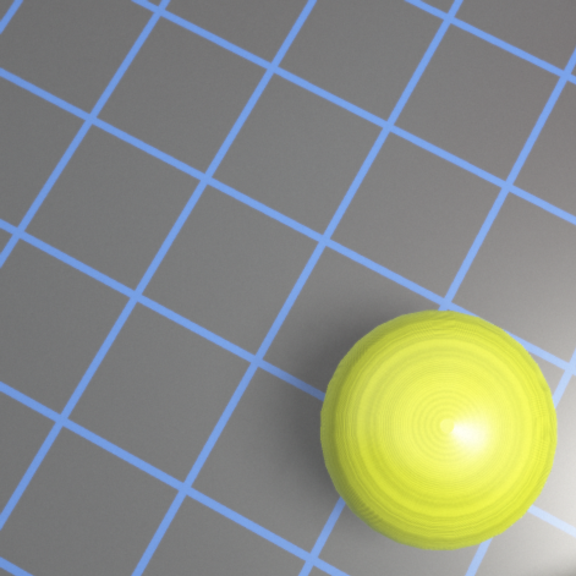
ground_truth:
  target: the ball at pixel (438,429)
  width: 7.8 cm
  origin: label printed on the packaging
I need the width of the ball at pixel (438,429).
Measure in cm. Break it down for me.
True size = 7.8 cm (your figure)
No estimate is needed, so the answer is 7.8 cm.
